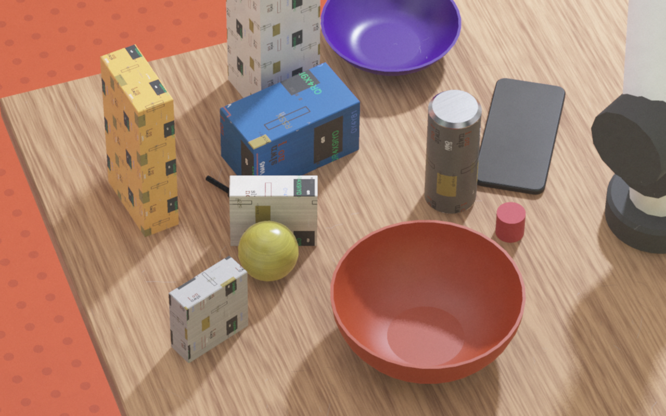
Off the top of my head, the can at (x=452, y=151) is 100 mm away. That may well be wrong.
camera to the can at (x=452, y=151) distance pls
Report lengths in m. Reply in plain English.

About 3.03m.

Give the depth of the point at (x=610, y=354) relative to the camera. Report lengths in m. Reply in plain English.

2.98m from the camera.

